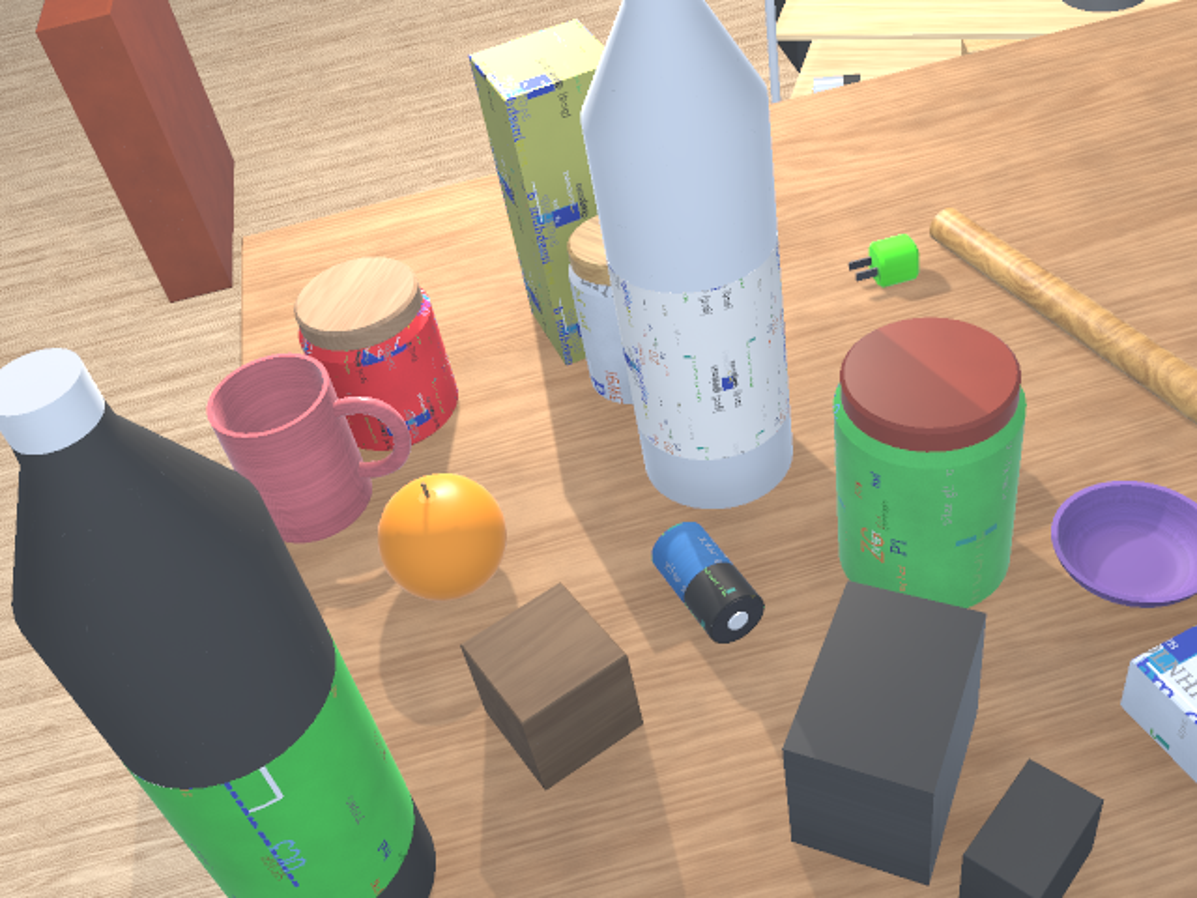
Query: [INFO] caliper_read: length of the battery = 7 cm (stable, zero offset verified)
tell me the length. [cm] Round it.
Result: 7
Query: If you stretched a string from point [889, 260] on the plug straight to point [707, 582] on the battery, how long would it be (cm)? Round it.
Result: 30
